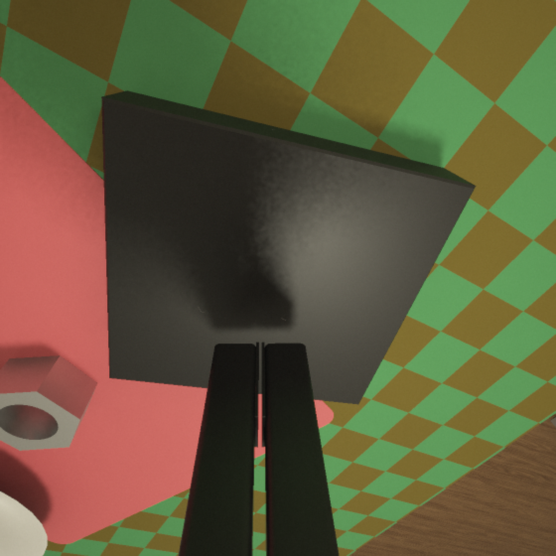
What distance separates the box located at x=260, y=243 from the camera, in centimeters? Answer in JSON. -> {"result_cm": 10.8}
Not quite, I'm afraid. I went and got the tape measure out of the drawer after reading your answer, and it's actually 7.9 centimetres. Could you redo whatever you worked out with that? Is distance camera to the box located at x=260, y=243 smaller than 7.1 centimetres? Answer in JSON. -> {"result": false}
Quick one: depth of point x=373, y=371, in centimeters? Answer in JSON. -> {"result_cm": 10.4}
